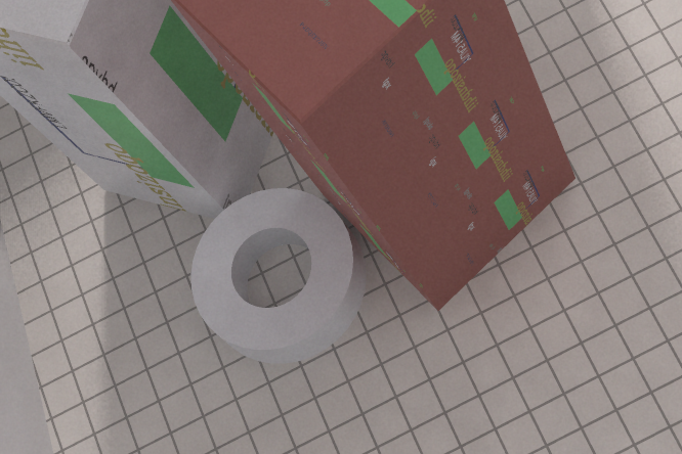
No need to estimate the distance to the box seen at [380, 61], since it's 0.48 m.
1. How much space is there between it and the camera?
0.48 m.
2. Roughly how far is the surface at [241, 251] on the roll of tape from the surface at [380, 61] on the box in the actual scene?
~0.18 m.
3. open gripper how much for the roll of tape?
~0.07 m.
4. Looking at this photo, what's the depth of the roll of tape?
~0.64 m.
